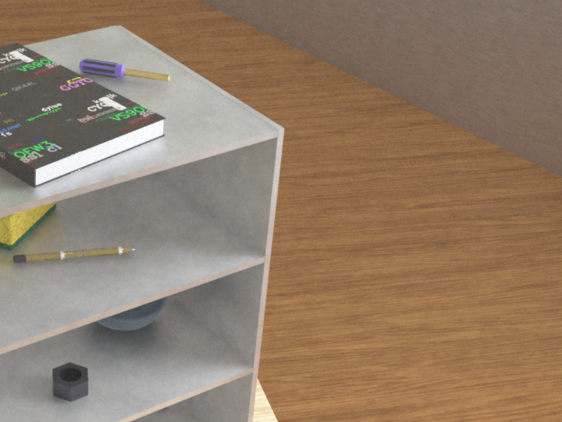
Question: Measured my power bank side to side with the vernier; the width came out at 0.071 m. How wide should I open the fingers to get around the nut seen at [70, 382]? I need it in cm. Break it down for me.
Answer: Distance ≈ 131.2 cm
Opposite edges: (52, 382), (88, 382)
Span in pixels = 88 − 52 = 36 px
Focal length ≈ 1210 px
Physical span = distance × span in pixels / focal length = 131.2 × 36 / 1210 = 3.9 cm
